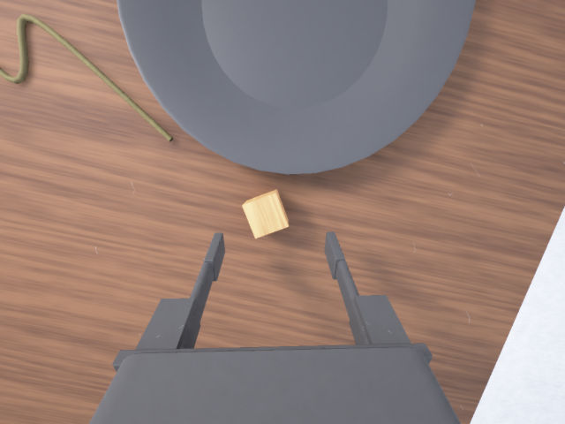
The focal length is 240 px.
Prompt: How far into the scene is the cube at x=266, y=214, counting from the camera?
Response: 7.2in, roughly.

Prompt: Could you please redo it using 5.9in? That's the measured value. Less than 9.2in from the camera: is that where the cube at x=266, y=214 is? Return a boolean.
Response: True

